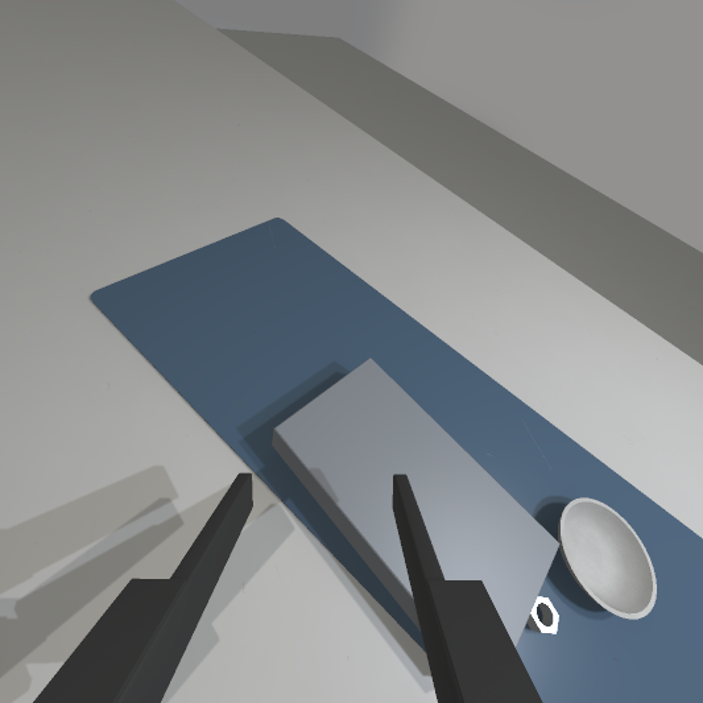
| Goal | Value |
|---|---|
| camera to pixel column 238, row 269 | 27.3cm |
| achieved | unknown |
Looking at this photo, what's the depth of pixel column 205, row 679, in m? 0.172 m.
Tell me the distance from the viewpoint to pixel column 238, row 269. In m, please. 0.345 m.
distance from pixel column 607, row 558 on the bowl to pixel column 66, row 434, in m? 0.425 m.
